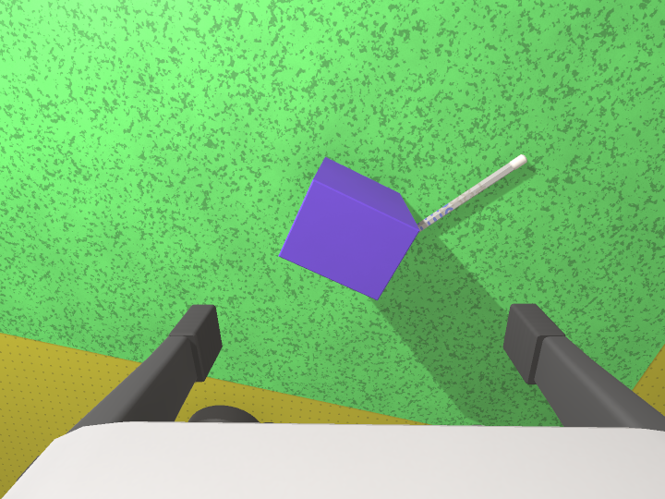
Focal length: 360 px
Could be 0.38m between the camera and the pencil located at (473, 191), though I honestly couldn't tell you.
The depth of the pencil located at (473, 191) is 0.274m.
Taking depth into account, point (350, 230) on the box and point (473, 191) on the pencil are 0.127m apart.
